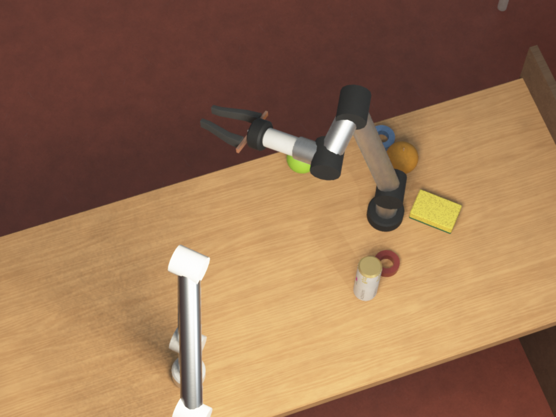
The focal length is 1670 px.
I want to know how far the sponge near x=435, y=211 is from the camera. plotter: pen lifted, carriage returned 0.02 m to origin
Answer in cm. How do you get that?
Real size: about 7.2 cm
Edges: (429, 225), (440, 197)
Apparent size = sqrt((440 - 429)^2 + (225 - 197)^2) = 30 px
Distance = focal length * real size / apparent size = 1670 * 7.2 / 30 = 400.8 cm
